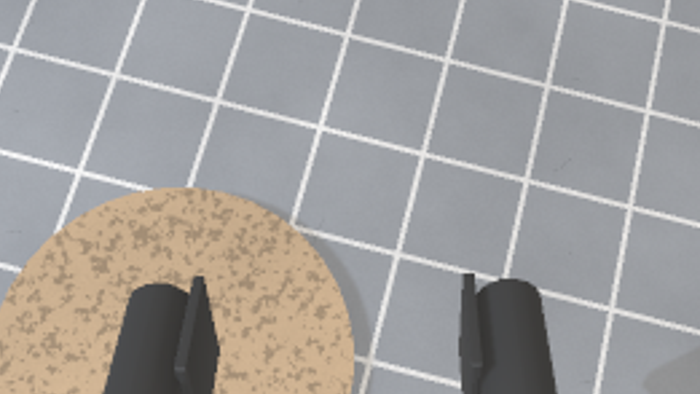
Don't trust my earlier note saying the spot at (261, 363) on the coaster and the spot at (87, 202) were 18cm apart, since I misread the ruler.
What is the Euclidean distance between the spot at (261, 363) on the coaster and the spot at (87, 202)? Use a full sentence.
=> Between the spot at (261, 363) on the coaster and the spot at (87, 202), the distance is 6.4cm.
